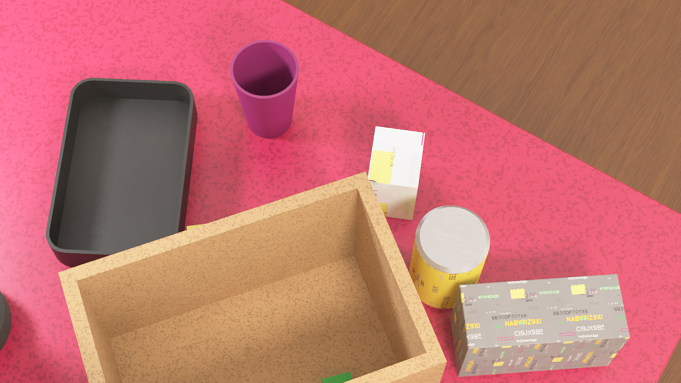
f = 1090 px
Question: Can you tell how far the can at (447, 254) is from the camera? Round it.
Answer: 107 centimeters

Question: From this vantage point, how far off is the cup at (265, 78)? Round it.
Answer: 124 centimeters

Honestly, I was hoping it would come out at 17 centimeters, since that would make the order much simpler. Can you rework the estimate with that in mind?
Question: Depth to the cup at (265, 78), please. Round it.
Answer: 124 centimeters

